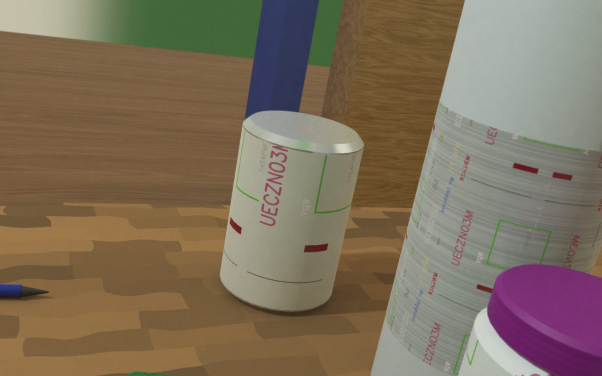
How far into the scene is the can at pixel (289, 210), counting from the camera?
The distance from the camera to the can at pixel (289, 210) is 38 cm.

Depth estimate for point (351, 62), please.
The range from the camera to point (351, 62) is 180.1 cm.

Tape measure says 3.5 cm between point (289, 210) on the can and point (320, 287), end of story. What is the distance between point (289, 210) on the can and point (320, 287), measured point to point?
Point (289, 210) on the can and point (320, 287) are 3.5 cm apart.

